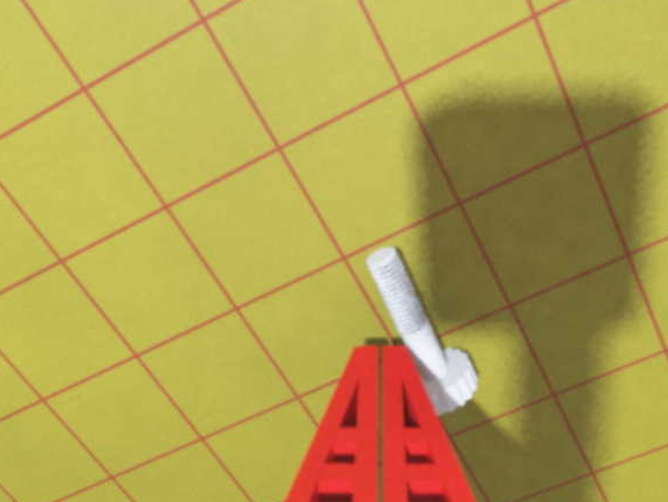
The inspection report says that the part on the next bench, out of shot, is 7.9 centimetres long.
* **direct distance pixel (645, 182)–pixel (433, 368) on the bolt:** 5.2 centimetres.
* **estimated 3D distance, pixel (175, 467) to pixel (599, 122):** 11.6 centimetres.
